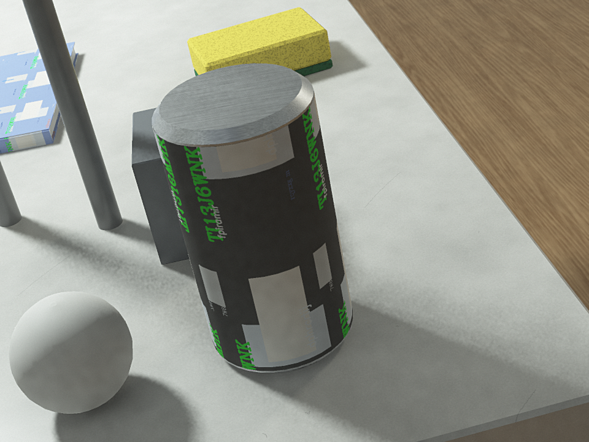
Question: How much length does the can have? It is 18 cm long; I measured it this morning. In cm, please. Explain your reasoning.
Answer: Physical span = 18.0 cm, as given
Answer: 18.0 cm
